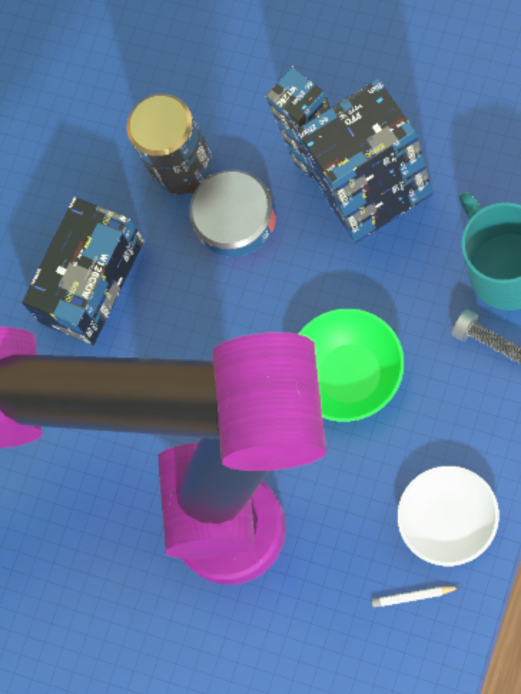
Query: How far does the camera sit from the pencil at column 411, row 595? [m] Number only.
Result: 2.21
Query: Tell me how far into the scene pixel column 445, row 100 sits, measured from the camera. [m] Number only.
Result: 2.35
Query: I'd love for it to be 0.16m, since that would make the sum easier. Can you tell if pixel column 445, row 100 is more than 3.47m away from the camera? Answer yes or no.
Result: no
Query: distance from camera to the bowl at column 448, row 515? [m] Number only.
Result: 2.23
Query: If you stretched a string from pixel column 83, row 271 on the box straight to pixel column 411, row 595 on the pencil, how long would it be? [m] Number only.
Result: 0.45
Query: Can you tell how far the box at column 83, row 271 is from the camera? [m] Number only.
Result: 2.29
